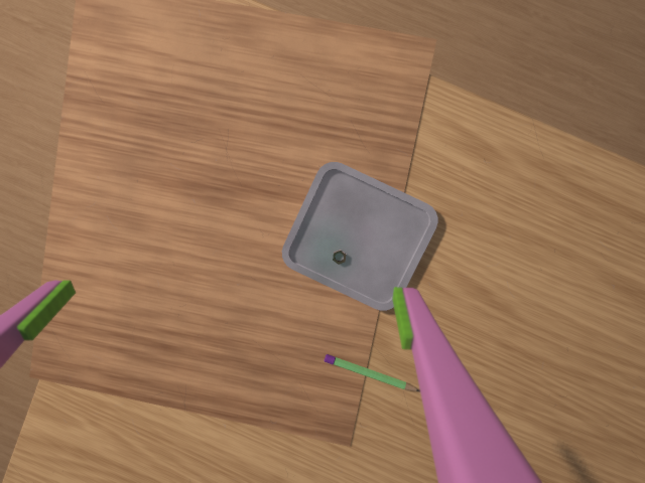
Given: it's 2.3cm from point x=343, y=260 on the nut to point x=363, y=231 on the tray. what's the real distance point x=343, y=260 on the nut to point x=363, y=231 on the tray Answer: 2.3cm
